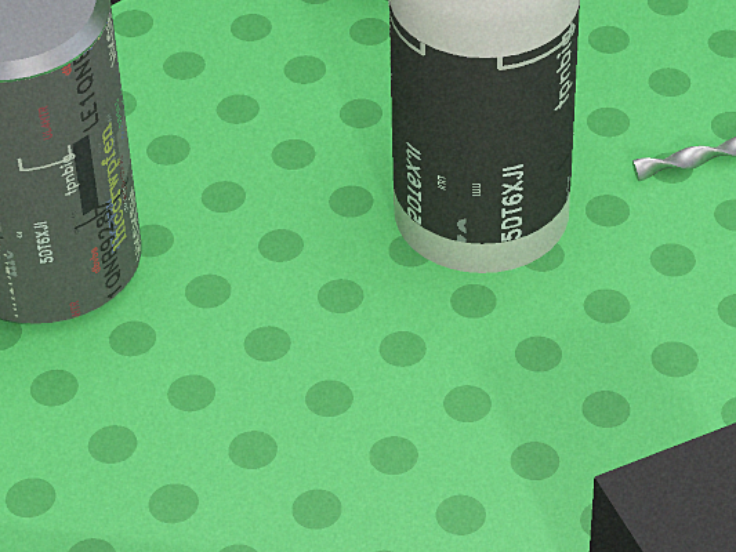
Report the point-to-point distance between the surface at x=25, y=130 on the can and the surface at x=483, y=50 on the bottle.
Roughly 14.8 centimetres.
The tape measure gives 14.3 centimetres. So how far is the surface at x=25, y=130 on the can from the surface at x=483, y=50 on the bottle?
It comes to 14.3 centimetres.
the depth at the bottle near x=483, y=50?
It's 76.1 centimetres away.
